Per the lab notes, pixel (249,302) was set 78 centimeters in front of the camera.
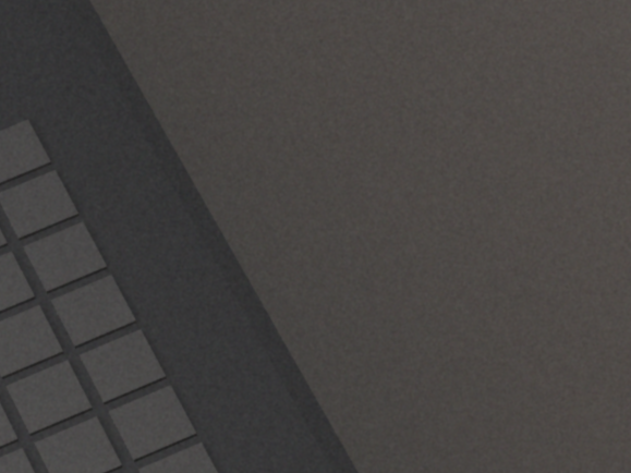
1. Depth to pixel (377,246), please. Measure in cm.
73
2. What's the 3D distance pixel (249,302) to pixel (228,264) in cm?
1
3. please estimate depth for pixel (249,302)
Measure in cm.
78
